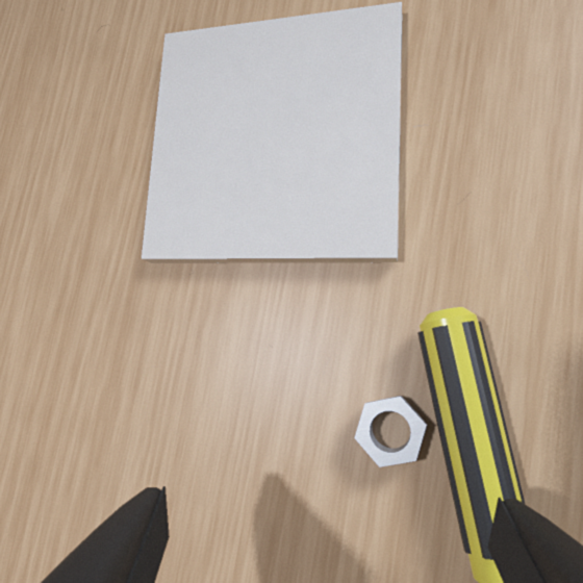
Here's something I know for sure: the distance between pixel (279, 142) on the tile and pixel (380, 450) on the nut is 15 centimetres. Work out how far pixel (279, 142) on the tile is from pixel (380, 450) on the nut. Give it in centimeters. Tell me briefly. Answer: Straight line: 15 centimetres.
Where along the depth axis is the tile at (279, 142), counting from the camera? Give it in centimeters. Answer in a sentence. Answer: The depth is 24 centimetres.
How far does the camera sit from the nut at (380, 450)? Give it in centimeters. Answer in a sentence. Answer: The depth is 20 centimetres.
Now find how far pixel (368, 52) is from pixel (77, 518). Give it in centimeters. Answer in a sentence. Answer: It comes to 27 centimetres.
